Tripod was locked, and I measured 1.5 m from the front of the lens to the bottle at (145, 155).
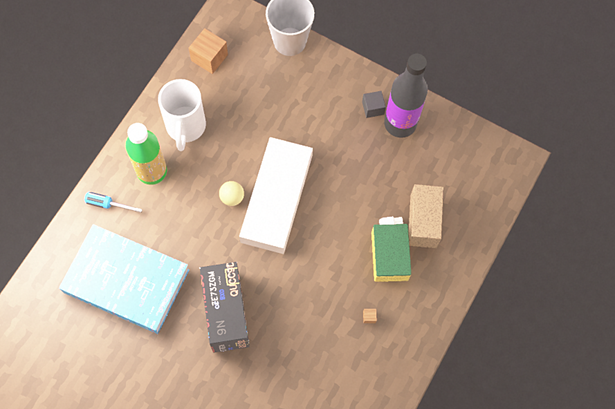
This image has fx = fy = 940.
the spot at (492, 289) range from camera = 2.43 m
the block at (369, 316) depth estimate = 1.52 m
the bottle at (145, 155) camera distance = 1.5 m
